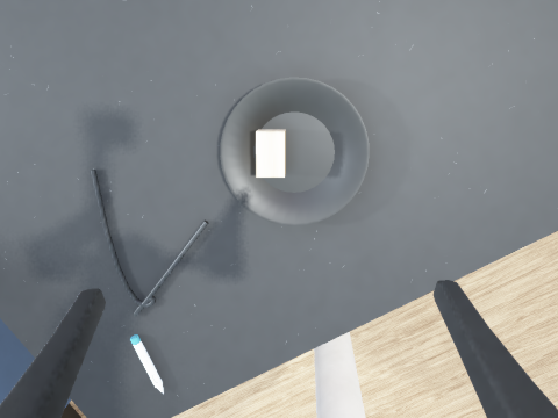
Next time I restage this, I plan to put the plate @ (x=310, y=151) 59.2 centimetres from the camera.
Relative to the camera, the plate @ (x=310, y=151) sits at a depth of 41.4 centimetres.
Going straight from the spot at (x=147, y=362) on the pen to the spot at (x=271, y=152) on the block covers 31 centimetres.
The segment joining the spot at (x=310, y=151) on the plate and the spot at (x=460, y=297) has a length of 30.8 centimetres.
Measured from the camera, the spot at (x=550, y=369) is 144.4 centimetres away.
